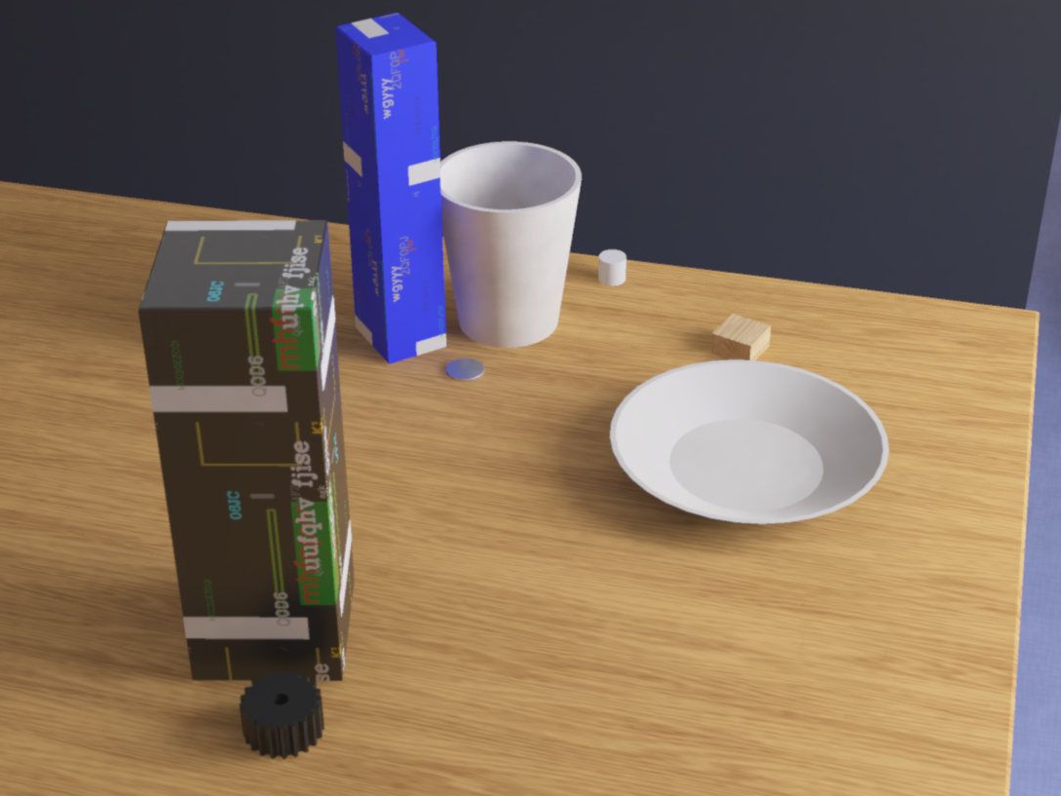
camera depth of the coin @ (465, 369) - 107.3 cm
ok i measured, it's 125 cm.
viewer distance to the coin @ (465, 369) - 125 cm
